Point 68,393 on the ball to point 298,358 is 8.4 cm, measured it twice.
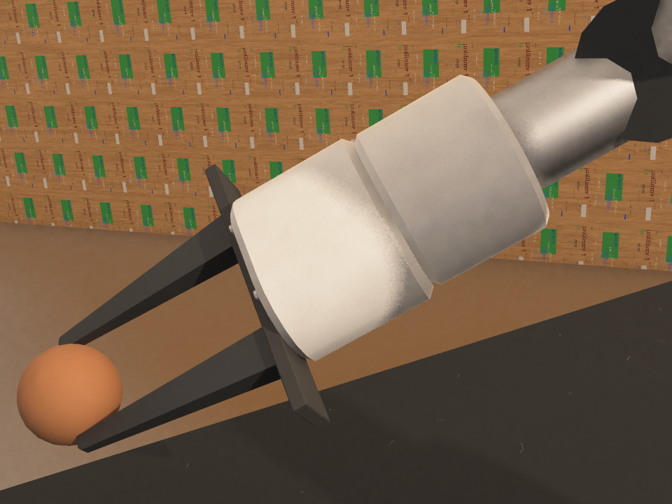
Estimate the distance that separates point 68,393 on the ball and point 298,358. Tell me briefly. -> Using the given value, 8.4 cm.
